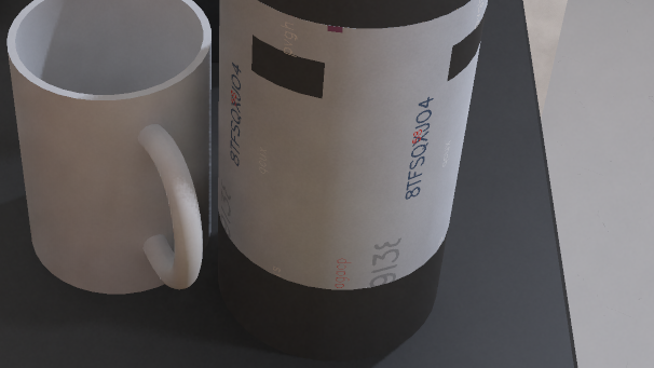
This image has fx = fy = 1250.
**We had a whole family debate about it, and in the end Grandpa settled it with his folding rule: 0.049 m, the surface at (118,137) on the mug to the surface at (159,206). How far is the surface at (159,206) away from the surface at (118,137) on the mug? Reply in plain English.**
That's given as 0.049 m.

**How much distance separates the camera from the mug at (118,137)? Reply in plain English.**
0.524 m.

